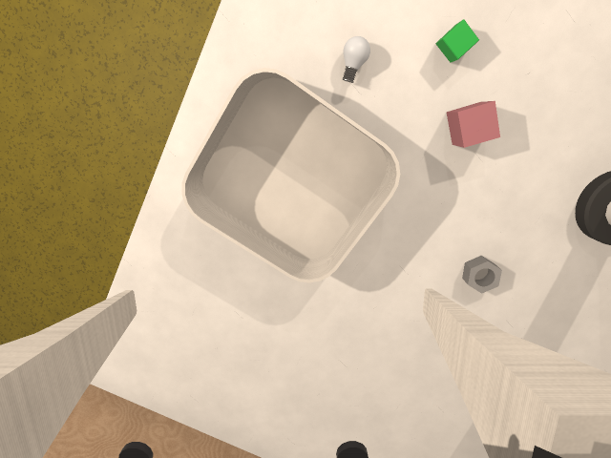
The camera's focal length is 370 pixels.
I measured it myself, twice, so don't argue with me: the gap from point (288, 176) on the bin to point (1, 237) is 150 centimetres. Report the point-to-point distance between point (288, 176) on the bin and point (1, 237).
150 centimetres.

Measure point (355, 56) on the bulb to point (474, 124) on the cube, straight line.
14.1 centimetres.

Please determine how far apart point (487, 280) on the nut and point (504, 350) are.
42.5 centimetres.

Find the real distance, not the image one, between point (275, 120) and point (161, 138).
98.5 centimetres.

